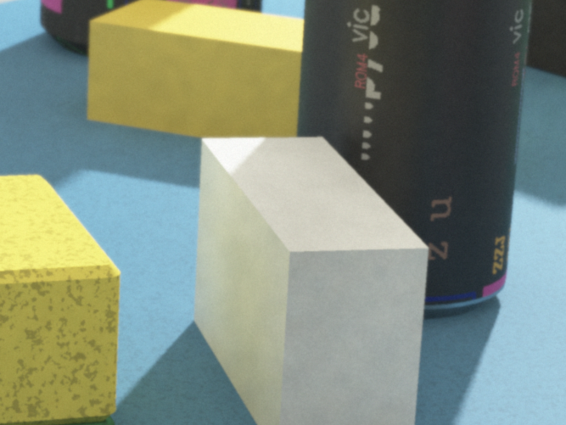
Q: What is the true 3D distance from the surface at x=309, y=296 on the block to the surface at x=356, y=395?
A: 24 mm.
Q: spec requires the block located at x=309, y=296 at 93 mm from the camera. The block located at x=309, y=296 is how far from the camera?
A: 452 mm.
